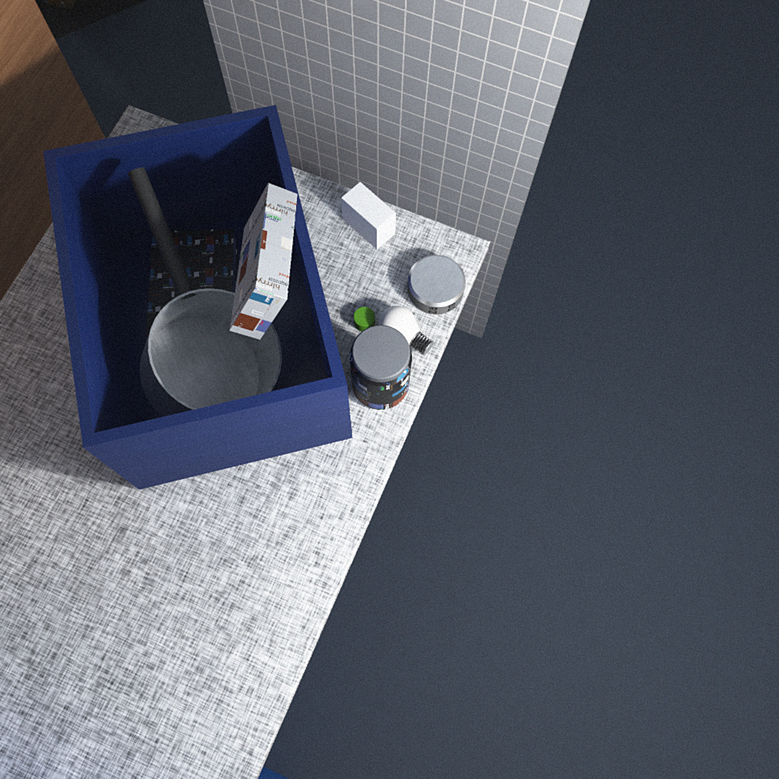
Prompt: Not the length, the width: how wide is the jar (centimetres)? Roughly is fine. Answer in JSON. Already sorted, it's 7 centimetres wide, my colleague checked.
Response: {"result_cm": 7}

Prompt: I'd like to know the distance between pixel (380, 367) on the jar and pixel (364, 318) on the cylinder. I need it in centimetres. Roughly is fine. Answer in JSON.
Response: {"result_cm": 14}

